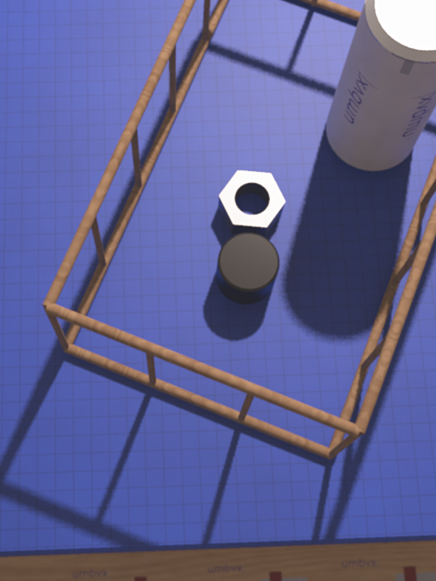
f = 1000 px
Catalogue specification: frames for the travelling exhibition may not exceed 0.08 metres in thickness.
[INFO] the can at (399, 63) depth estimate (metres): 0.47
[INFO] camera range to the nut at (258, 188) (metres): 0.57
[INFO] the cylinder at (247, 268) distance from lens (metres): 0.54
